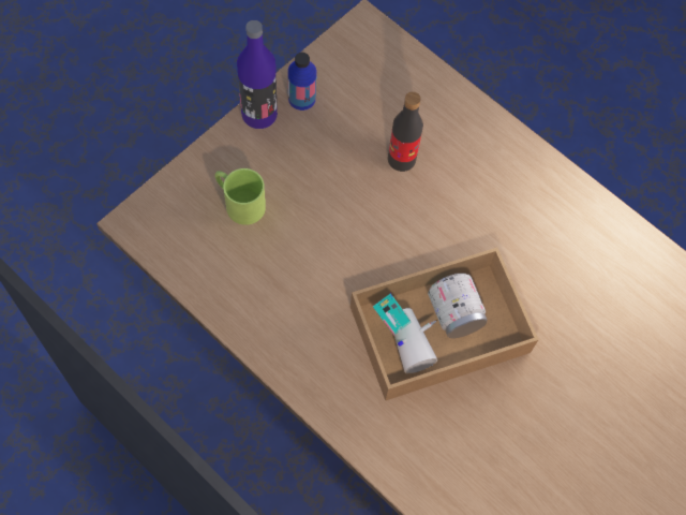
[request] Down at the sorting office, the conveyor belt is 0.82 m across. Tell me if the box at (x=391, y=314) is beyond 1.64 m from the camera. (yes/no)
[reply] yes
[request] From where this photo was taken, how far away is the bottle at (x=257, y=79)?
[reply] Approximately 2.04 m.
